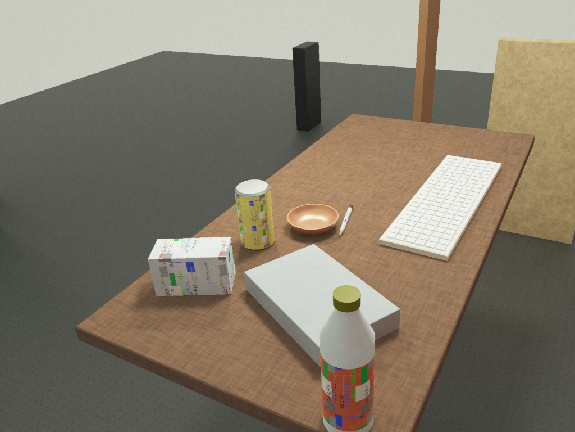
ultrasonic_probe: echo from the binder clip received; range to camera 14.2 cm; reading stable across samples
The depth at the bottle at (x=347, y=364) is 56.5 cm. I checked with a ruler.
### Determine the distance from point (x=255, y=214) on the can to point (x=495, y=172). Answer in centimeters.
59.4 cm.

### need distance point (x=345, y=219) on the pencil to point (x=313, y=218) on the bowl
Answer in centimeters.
6.8 cm.

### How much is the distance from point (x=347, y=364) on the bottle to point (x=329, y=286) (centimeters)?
26.6 cm.

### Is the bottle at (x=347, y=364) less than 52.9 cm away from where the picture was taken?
No.

